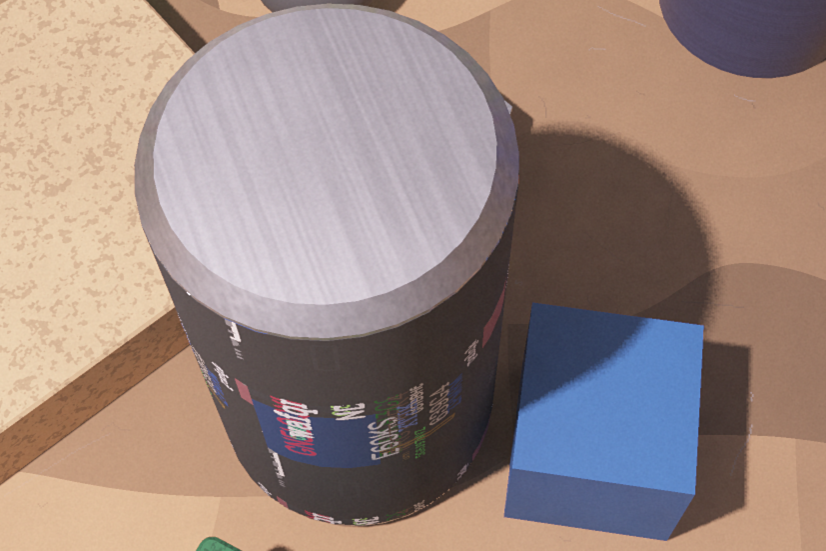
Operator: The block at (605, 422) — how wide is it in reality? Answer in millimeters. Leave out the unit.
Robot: 39
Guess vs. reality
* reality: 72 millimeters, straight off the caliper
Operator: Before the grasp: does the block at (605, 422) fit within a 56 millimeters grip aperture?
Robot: no
